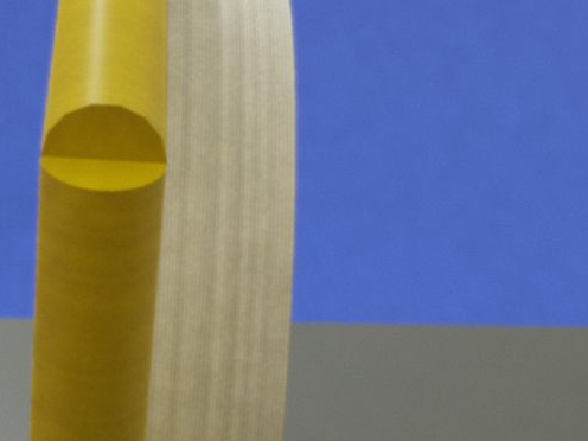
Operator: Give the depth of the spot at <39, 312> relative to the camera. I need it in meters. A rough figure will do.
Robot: 0.21
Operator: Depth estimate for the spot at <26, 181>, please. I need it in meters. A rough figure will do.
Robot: 2.98
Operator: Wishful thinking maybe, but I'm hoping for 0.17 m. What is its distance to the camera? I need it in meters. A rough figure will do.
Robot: 2.98
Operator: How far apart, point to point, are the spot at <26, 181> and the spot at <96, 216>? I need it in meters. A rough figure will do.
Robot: 2.81
